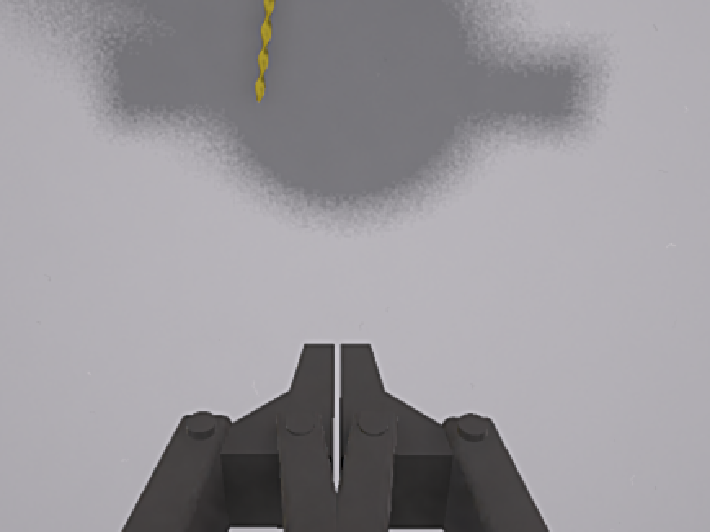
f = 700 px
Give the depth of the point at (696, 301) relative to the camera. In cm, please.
Around 28.9 cm.
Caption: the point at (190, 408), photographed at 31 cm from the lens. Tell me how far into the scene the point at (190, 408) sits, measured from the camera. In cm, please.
31 cm.
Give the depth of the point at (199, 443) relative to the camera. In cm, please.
Around 9.9 cm.
